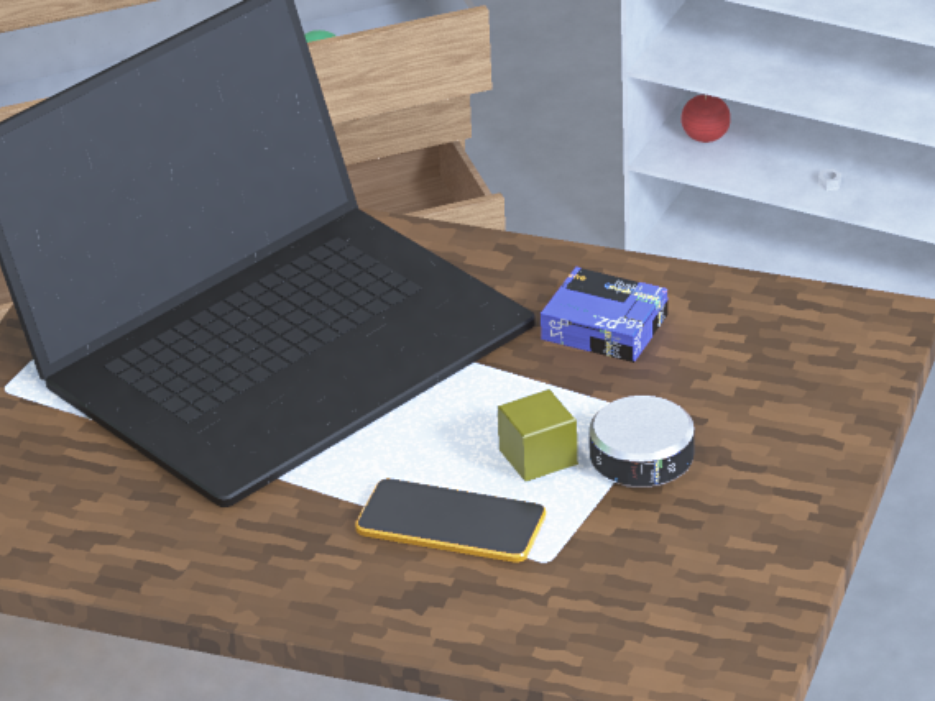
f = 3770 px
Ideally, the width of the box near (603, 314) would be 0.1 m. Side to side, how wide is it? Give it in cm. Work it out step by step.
Depth: about 319.7 cm
Edge pixels: (551, 301), (657, 327)
Size in pixels = sqrt((657 - 551)^2 + (327 - 301)^2) = 109 px
Actual size = depth * size in pixels / focal length = 319.7 * 109 / 3770 = 9.2 cm
